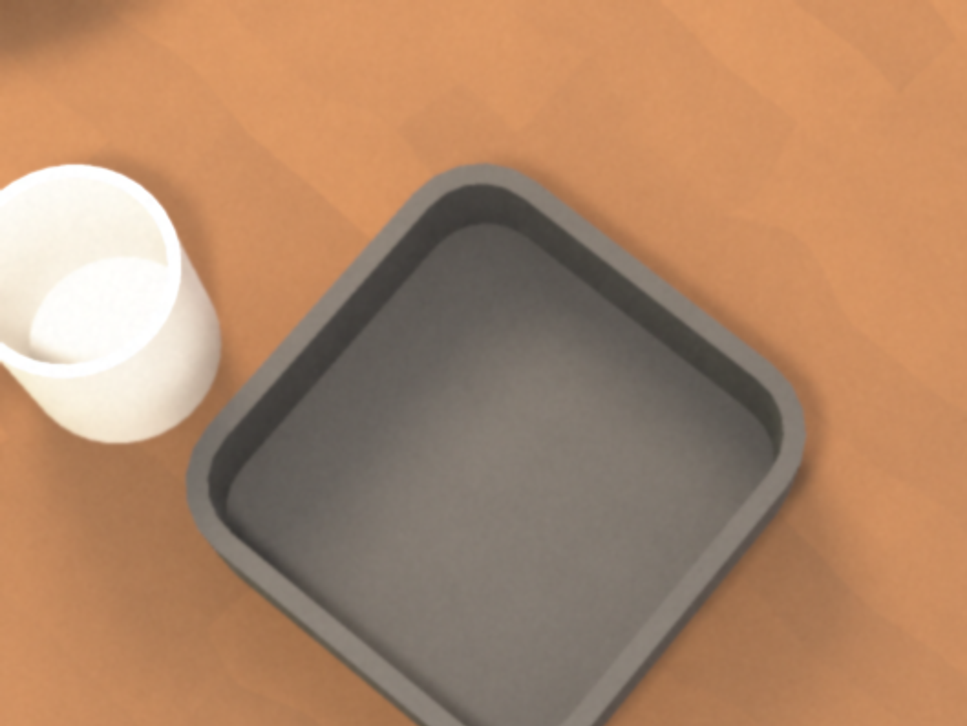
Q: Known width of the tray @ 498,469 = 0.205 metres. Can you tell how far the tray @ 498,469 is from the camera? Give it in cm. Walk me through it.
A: True size = 20.5 cm (from the question)
Edges: (312, 311), (688, 622)
Size in the image = sqrt((688 - 312)**2 + (622 - 311)**2) = 488 px
Focal length ~ 2330 px
Depth = focal length * true size / size in the image = 2330 * 20.5 / 488 = 97.9 cm
